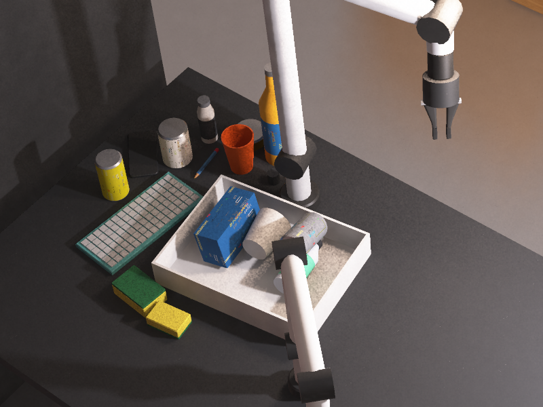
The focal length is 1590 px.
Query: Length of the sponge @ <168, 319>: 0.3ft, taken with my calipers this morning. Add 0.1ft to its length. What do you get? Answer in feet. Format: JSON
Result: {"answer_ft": 0.4}
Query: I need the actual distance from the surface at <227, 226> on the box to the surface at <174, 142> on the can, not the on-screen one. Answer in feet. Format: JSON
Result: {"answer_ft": 1}
